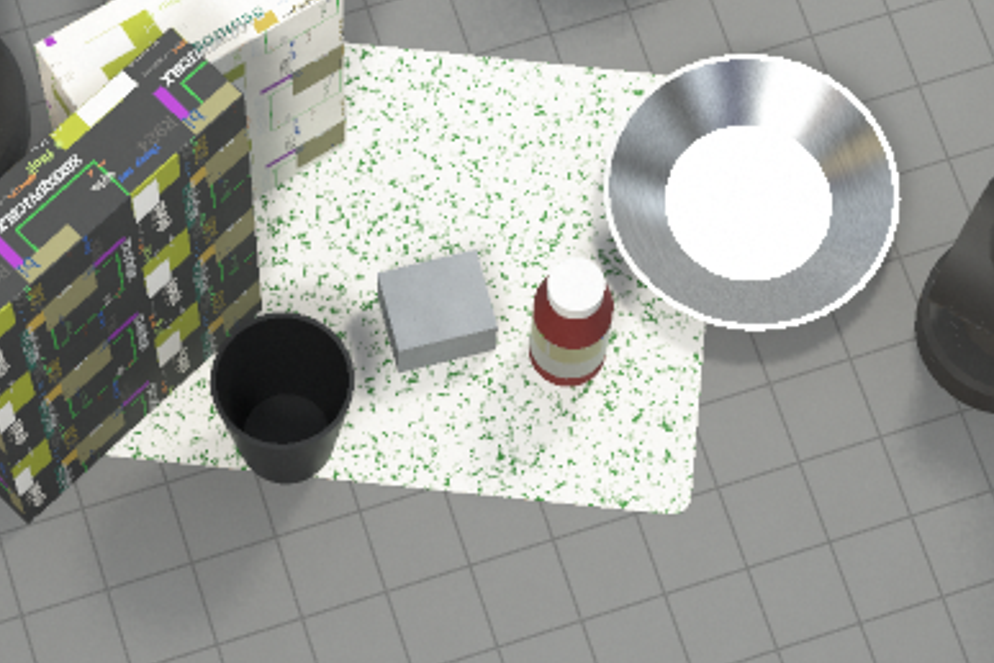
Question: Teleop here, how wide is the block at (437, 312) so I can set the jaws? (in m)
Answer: 0.06 m

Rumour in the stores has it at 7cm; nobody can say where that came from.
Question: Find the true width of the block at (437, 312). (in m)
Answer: 0.06 m

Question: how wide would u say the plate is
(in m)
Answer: 0.16 m

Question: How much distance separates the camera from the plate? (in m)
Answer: 2.15 m

